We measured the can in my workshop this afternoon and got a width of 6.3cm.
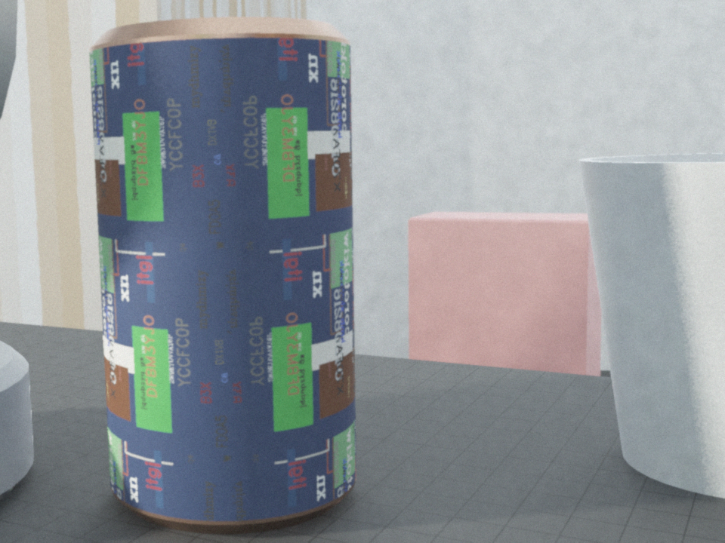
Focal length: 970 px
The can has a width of 6.3cm.
